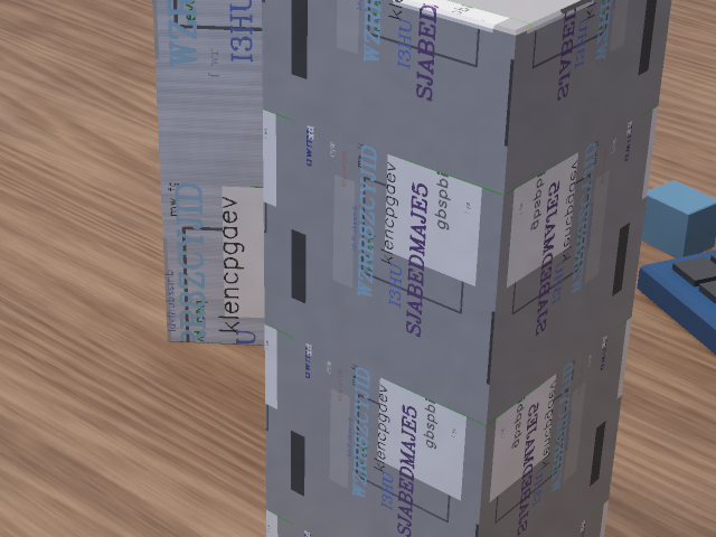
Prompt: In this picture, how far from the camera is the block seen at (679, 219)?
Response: Roughly 26.2 inches.

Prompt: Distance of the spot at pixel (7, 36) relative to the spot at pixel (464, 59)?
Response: It's about 23.8 inches.

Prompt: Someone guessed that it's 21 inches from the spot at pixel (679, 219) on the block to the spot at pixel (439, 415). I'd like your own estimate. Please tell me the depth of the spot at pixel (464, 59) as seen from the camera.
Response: 13.6 inches from the camera.

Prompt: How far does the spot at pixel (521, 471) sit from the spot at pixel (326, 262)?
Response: Looks like 3 inches.

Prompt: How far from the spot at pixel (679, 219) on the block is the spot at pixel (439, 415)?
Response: Around 11.9 inches, point to point.

